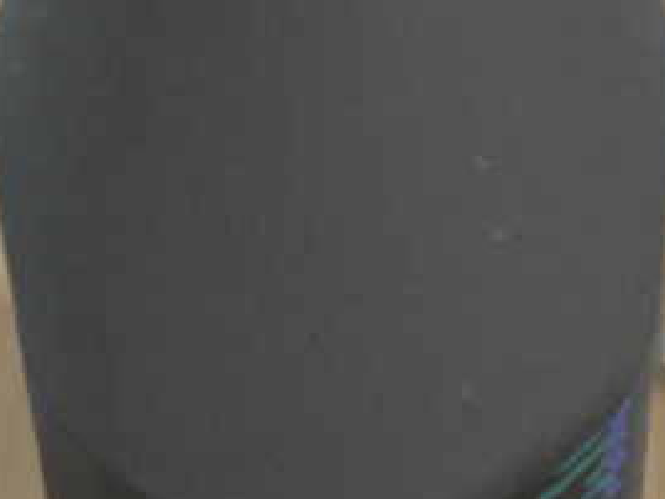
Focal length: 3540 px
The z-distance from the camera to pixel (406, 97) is 34.8 cm.
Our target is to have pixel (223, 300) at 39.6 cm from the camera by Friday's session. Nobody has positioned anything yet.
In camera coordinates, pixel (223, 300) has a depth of 36.1 cm.
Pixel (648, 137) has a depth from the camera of 37.4 cm.
